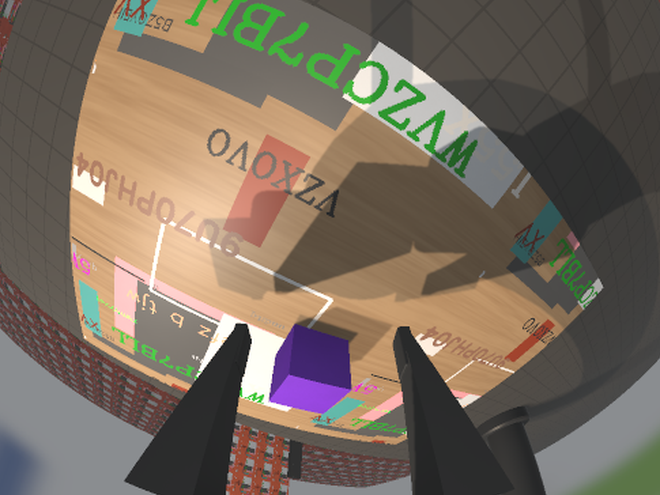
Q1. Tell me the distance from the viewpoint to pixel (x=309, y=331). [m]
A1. 0.178

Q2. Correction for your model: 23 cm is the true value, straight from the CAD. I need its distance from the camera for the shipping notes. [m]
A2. 0.23

